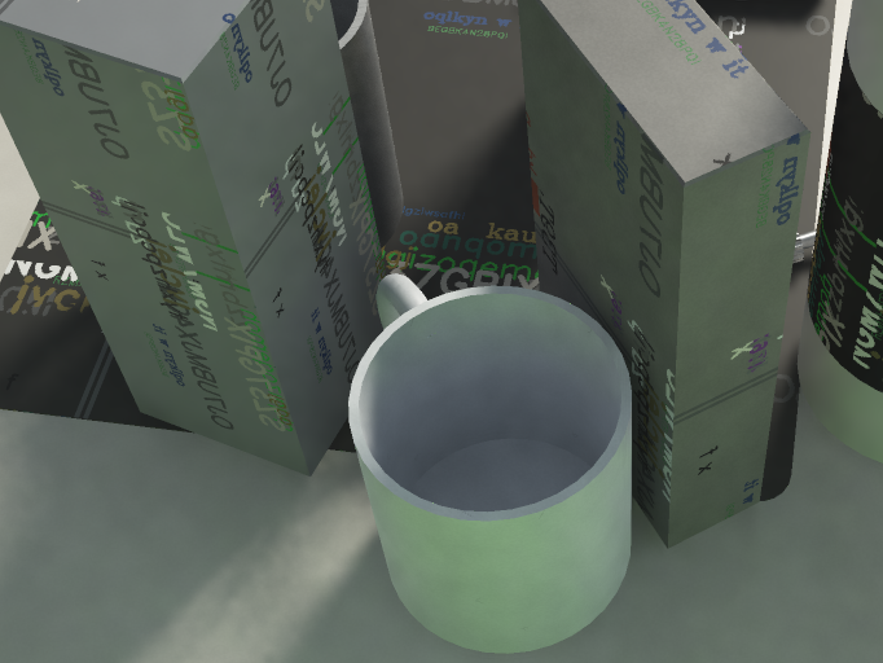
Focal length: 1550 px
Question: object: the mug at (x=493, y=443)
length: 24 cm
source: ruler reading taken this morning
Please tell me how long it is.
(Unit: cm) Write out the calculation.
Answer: Real size = 24.0 cm (your figure)
No estimate is needed, so the answer is 24.0 cm.
